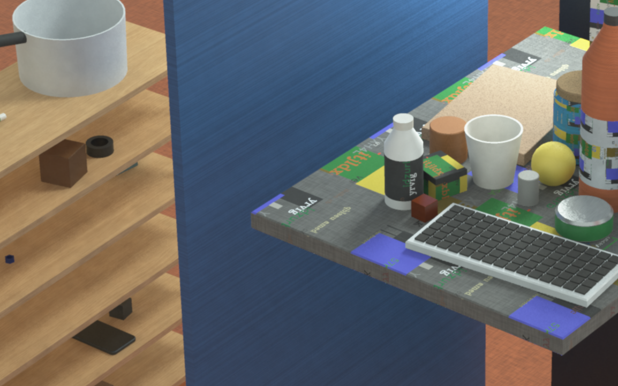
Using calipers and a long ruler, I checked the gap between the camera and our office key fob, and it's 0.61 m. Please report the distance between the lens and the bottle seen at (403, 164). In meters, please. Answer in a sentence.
The bottle seen at (403, 164) sits 4.08 m from the camera.

